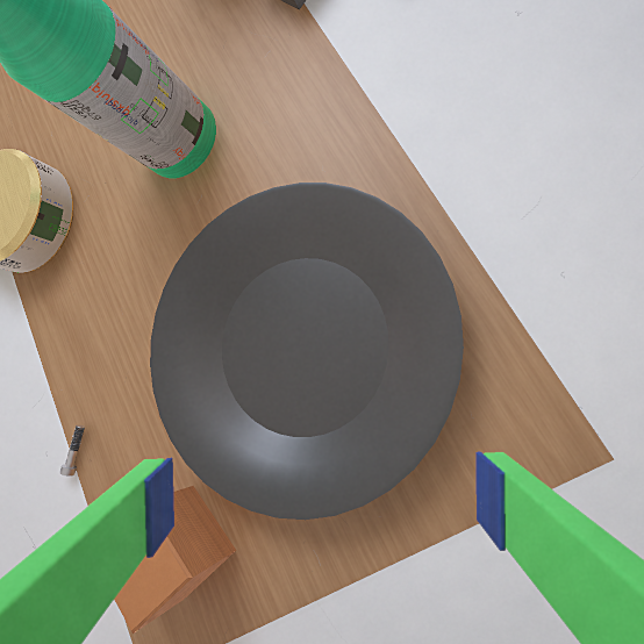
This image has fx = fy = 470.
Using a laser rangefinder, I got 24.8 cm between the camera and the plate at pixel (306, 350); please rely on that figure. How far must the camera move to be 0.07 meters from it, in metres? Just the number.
0.178

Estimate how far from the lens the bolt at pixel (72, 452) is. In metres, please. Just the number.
0.287

